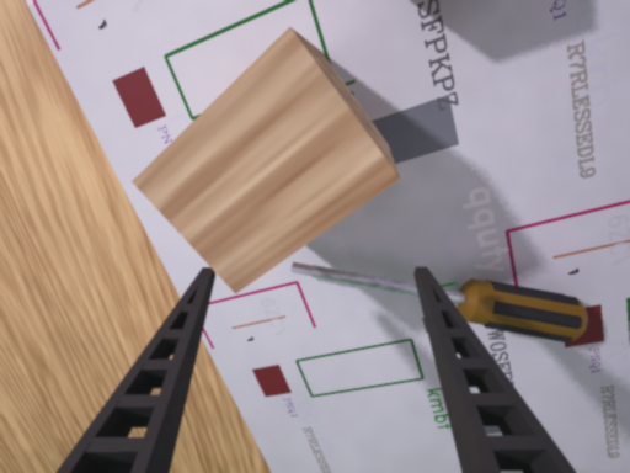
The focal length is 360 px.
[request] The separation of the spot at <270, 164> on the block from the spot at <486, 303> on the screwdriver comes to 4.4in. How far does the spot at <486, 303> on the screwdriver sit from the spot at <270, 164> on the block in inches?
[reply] 4.4in
